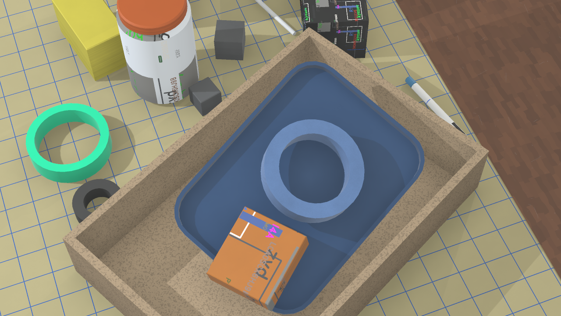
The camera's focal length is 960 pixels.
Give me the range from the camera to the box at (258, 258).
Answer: 38.8 inches
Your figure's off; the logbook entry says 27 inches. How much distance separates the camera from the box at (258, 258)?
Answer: 27 inches
